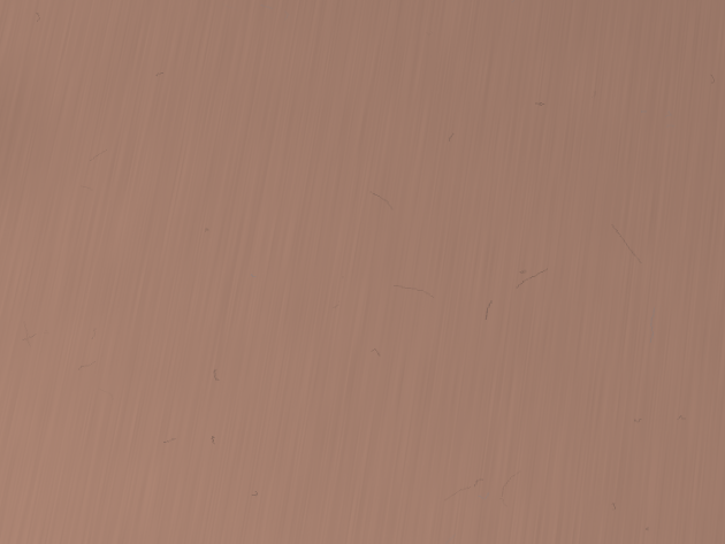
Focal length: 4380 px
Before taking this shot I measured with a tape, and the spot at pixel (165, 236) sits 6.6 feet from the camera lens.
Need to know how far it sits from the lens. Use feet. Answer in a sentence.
The distance between the lens and the spot at pixel (165, 236) is 6.6 feet.
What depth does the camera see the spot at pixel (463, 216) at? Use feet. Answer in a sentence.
Seen from the camera, the spot at pixel (463, 216) lies at a depth of 6.6 feet.
